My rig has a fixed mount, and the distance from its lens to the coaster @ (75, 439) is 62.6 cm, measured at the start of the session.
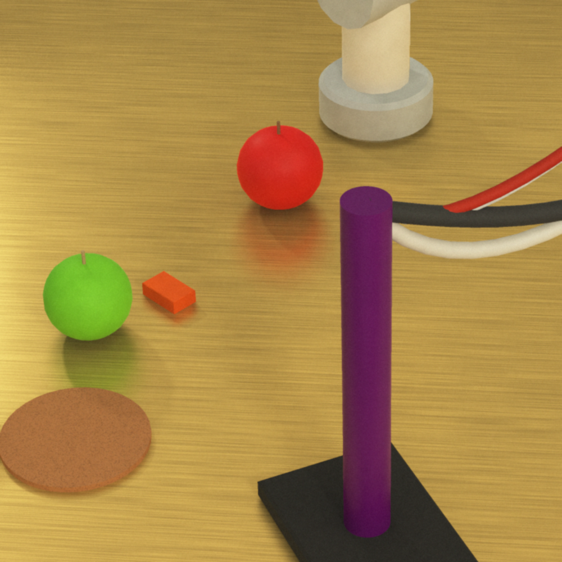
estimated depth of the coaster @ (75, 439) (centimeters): 62.6
